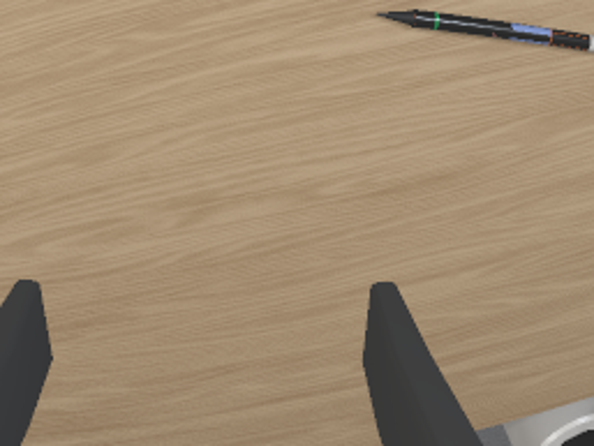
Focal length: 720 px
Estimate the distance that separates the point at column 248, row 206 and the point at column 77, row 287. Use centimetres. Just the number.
11.7

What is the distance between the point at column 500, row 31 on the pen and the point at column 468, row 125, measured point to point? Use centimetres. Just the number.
5.9

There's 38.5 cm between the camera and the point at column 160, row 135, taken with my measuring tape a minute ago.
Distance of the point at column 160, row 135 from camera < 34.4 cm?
No.

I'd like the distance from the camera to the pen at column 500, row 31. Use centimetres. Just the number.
36.5

